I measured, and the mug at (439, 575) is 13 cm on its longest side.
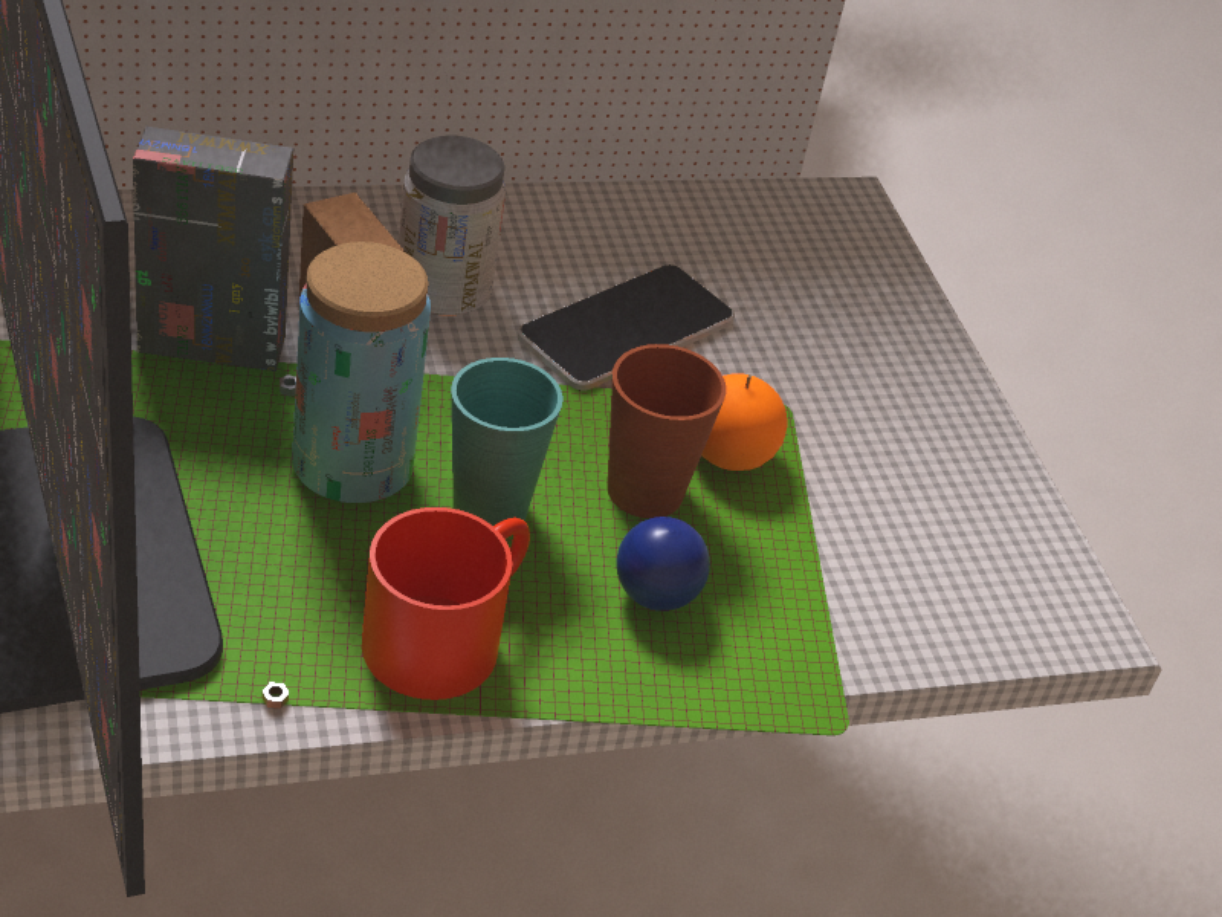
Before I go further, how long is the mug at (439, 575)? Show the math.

Real size ≈ 13.0 cm, as given
There's nothing to calculate: the length is 13.0 cm.
